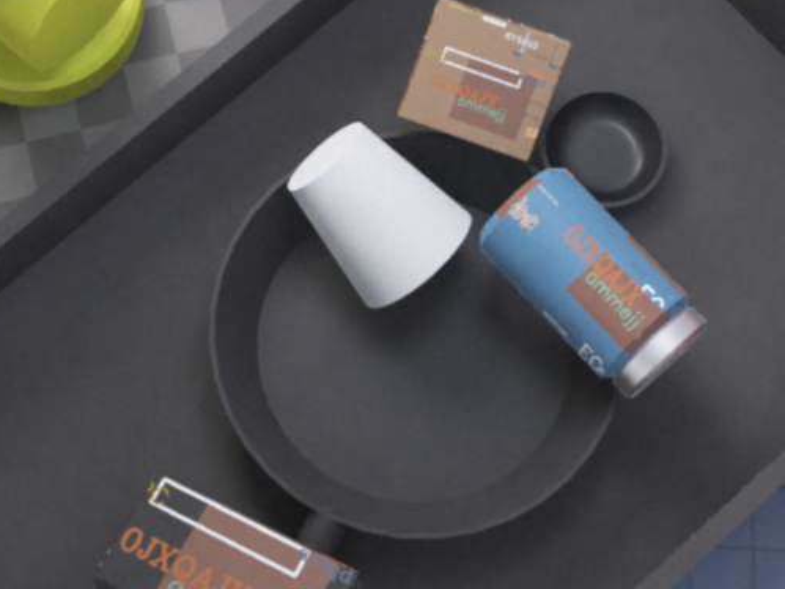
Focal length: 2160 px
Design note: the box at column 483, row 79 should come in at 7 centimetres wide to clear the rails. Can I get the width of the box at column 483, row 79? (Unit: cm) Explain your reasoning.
Depth ≈ 123.7 cm
Edges: (419, 55), (549, 102)
Size in the image = √((549 - 419)² + (102 - 55)²) = 138 px
True size = depth × size in the image / focal length = 123.7 × 138 / 2160 = 7.9 cm
